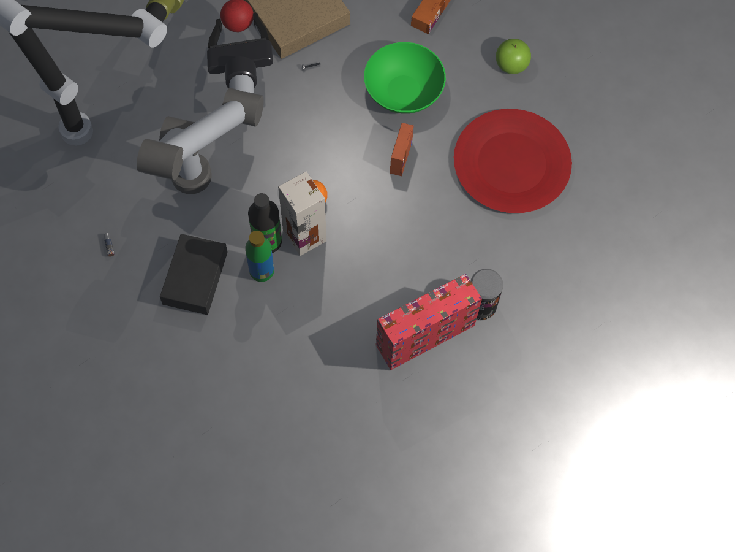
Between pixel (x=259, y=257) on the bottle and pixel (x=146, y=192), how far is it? Approximately 0.35 m
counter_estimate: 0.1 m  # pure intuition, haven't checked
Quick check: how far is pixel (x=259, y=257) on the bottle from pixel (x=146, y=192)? Approximately 0.35 m
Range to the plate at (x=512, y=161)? Approximately 2.71 m
